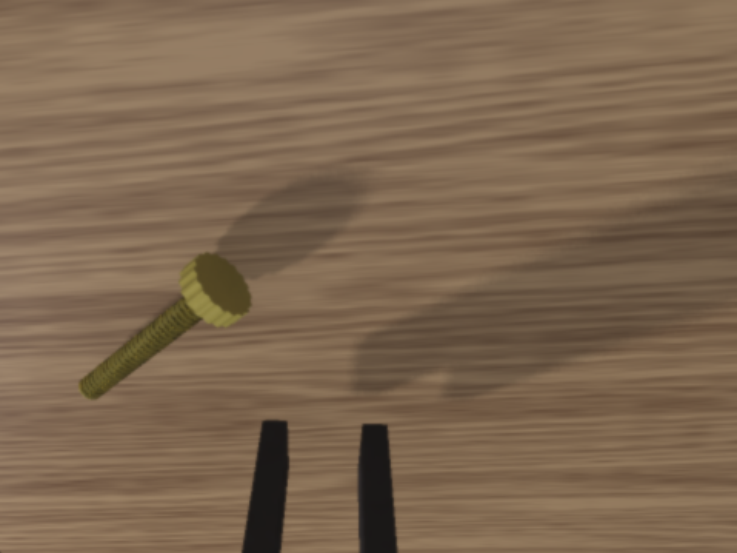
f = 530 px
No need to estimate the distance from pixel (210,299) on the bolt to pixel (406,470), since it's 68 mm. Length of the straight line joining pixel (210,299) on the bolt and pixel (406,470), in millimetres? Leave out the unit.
68

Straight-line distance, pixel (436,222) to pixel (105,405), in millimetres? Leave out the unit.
78

